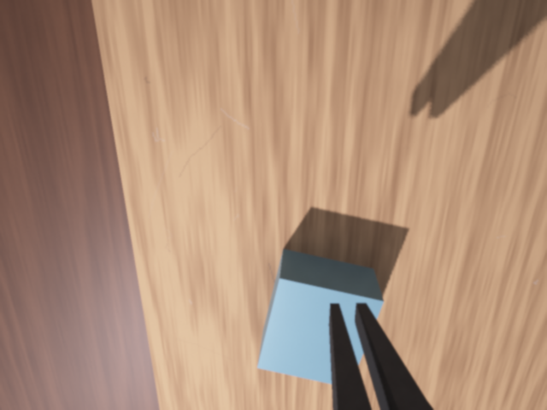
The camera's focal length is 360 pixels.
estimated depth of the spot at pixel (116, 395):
9.5 in
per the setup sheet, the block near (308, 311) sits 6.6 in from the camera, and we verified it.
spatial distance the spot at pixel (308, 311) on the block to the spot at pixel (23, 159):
6.2 in
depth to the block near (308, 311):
6.6 in
